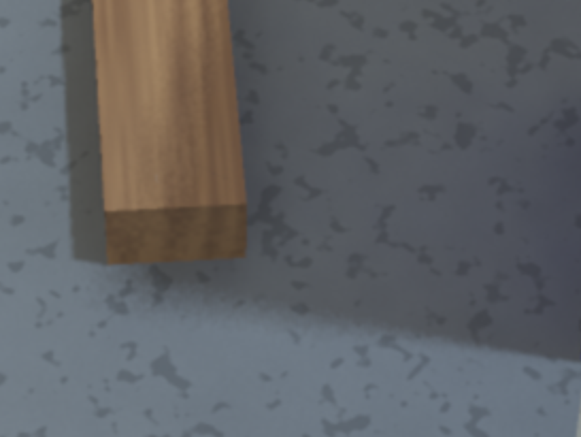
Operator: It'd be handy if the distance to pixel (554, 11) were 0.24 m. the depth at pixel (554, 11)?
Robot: approx. 0.641 m
